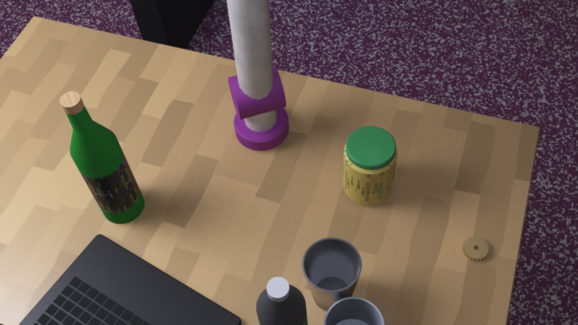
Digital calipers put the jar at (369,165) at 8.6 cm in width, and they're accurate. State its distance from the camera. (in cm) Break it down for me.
Real span ≈ 8.6 cm, as given
Endpoints: (343, 165), (395, 166)
Span in the image = √((395 − 343)² + (166 − 165)²) = 52 px
Focal length ≈ 670 px
Distance from the camera = focal length × real span / span in the image = 670 × 8.6 / 52 = 110.8 cm
